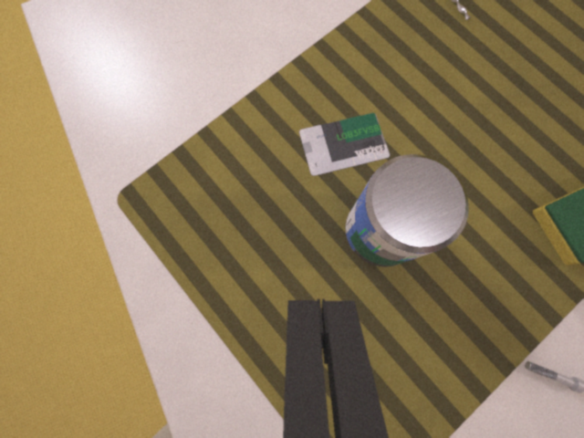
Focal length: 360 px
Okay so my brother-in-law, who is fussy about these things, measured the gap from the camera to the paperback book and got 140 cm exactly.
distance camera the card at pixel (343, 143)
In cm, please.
About 38 cm
